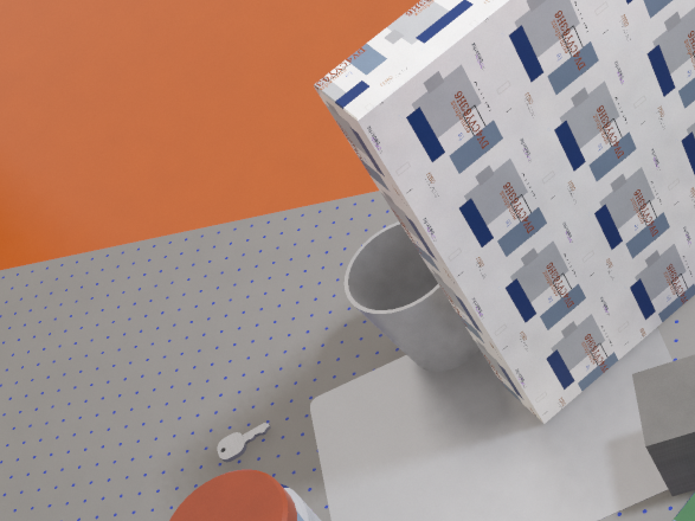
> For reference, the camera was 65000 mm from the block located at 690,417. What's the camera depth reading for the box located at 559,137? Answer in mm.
around 815 mm
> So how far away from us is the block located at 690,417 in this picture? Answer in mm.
65000 mm can't be right. It looks like about 804 mm.
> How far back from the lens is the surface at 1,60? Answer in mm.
around 3602 mm
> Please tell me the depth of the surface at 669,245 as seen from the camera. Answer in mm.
around 902 mm
